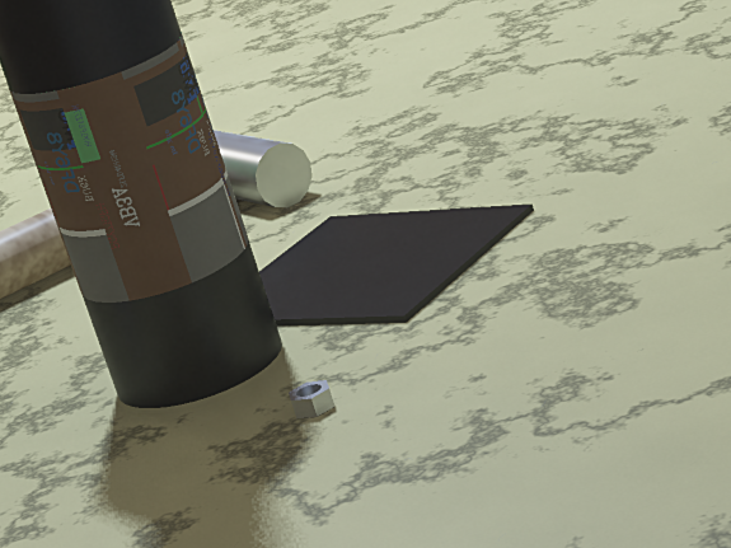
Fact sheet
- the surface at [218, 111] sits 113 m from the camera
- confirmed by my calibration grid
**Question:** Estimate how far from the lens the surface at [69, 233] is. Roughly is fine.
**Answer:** 77 centimetres

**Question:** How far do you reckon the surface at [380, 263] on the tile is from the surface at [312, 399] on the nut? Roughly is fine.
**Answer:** 12 centimetres

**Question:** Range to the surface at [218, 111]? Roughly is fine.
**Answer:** About 113 centimetres, going by the photo. Is 113 m a typo?

